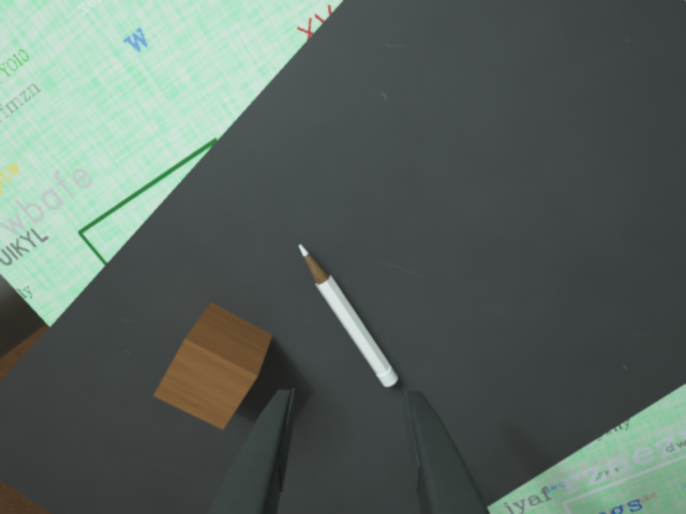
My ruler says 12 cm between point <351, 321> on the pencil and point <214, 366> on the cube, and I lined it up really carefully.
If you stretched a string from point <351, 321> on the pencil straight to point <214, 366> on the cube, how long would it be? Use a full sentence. As the crow flies, point <351, 321> on the pencil to point <214, 366> on the cube is 12 cm.
